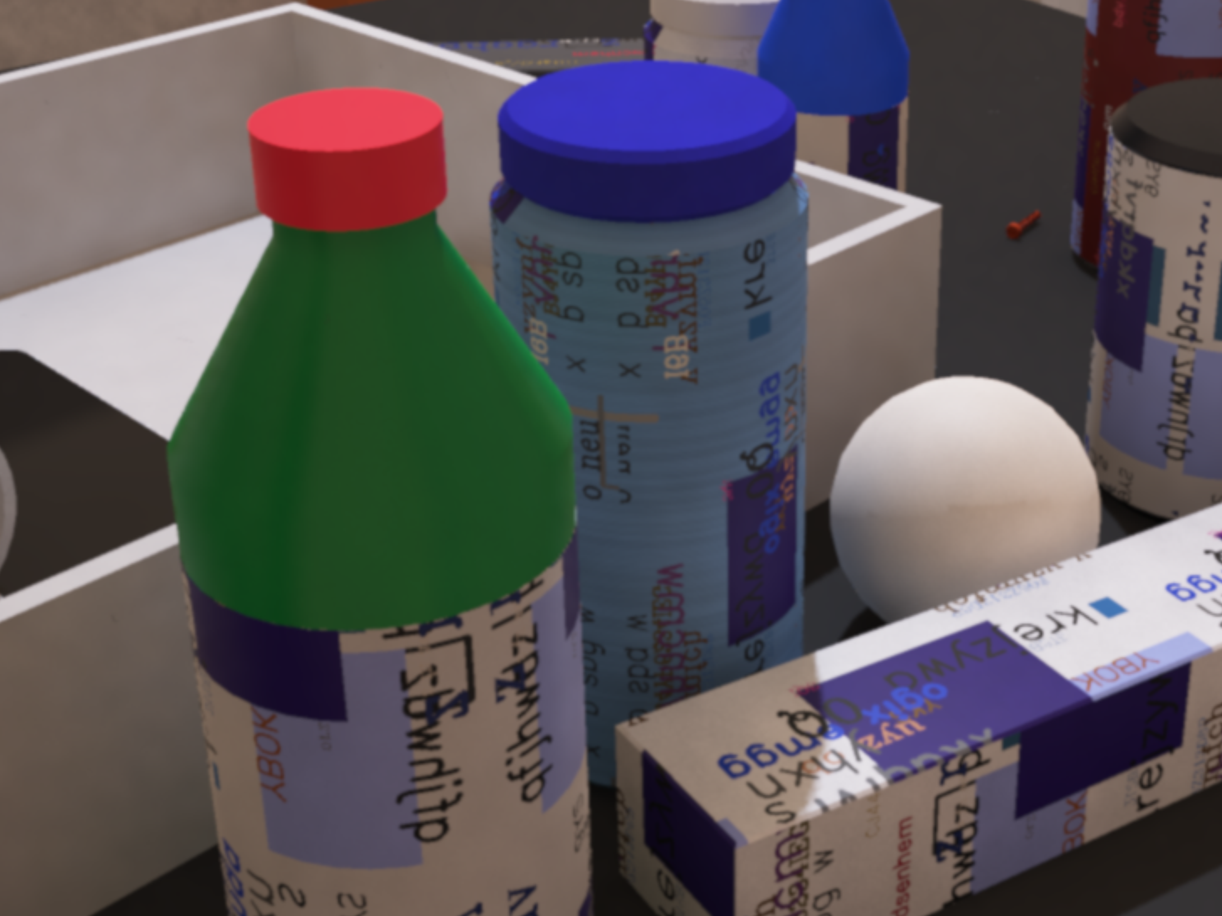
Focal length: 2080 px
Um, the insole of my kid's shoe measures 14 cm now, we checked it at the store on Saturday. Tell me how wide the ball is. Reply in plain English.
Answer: I'd say 6.3 cm.
